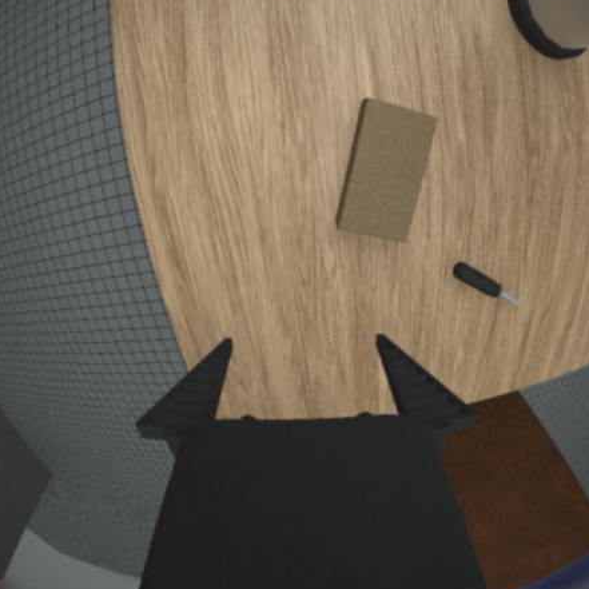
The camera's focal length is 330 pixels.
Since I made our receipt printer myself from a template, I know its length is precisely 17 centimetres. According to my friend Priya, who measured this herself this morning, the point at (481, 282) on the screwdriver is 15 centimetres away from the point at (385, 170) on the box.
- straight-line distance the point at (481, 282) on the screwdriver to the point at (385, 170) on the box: 15 centimetres
